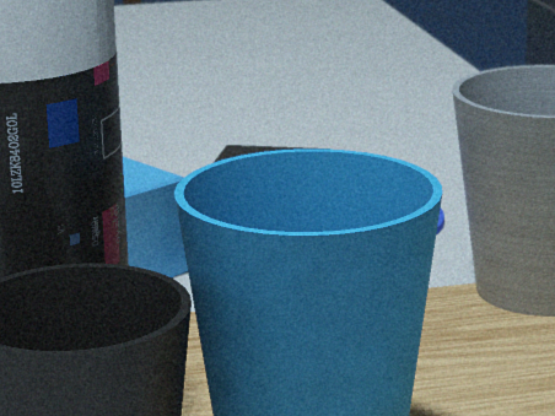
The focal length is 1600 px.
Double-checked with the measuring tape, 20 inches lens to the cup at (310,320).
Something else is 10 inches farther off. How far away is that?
That would be 30 inches.
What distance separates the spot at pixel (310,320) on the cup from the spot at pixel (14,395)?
It comes to 3.8 inches.
